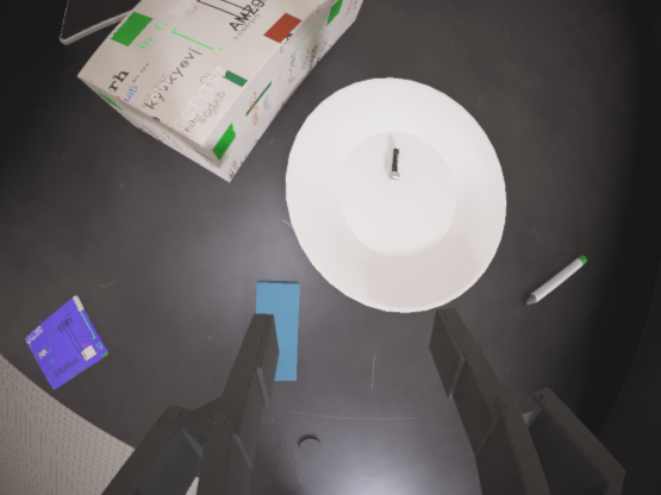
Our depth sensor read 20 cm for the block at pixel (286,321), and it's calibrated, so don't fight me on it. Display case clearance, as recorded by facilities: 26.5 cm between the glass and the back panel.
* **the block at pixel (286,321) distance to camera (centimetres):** 20
